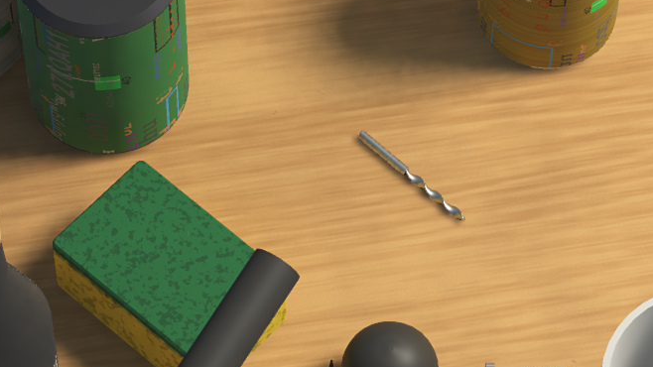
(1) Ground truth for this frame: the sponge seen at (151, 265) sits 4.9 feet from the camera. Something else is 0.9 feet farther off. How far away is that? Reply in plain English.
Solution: That would be 5.8 feet.
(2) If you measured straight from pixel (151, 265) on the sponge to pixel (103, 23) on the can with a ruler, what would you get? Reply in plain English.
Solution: I get 0.4 feet.
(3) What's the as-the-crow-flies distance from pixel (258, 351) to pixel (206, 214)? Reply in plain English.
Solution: I get 0.2 feet.
